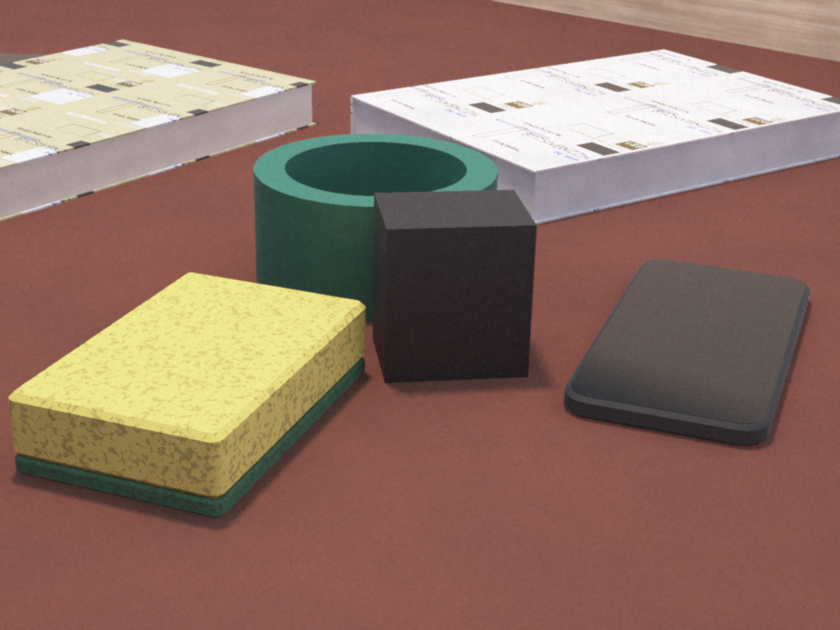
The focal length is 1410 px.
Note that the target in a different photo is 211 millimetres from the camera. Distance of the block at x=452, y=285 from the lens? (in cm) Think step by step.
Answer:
Physical span ≈ 5.9 cm
Endpoints: (373, 286), (532, 286)
Span in the image = 532 − 373 = 159 px
Depth = focal length × physical span ÷ span in the image = 1410 × 5.9 ÷ 159 = 52.3 cm
